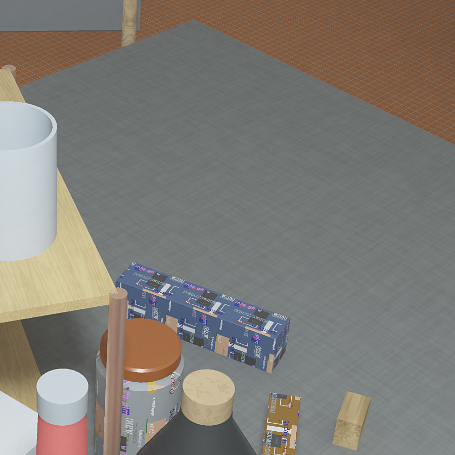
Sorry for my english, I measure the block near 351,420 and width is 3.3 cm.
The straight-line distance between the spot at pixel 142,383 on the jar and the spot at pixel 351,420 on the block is 28.5 cm.
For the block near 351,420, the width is 3.3 cm.
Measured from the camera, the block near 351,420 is 142.2 cm away.
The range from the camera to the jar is 130.5 cm.
